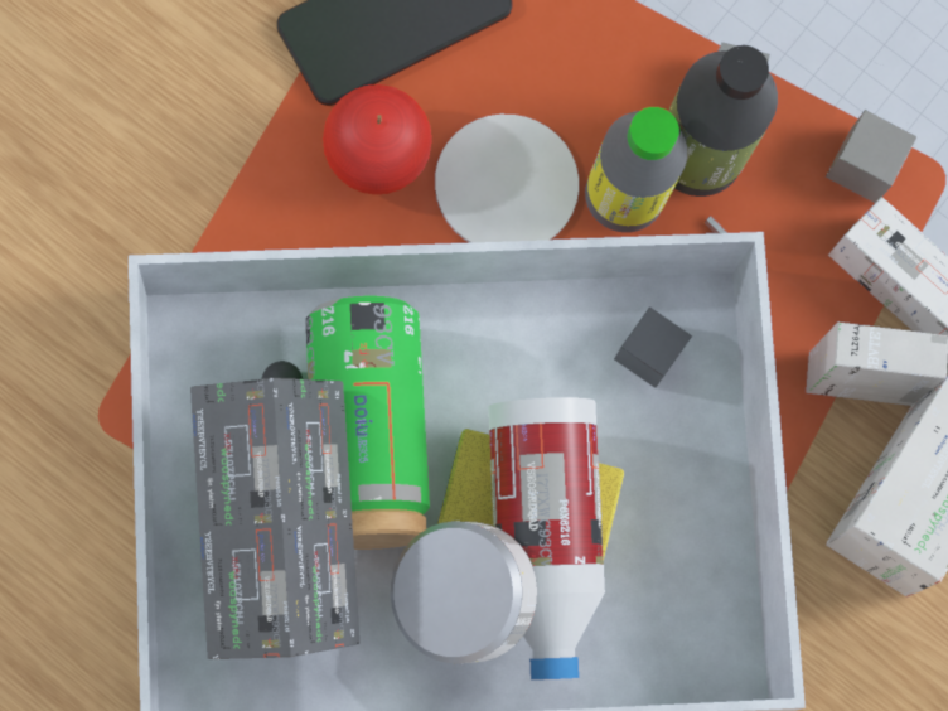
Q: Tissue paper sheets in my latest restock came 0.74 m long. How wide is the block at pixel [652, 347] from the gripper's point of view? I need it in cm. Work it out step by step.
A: Depth: about 134.9 cm
Endpoints: (632, 333), (673, 362)
Span in pixels = sqrt((673 - 632)^2 + (362 - 333)^2) = 50 px
Focal length: about 2100 px
Real span = depth * span in pixels / focal length = 134.9 * 50 / 2100 = 3.2 cm
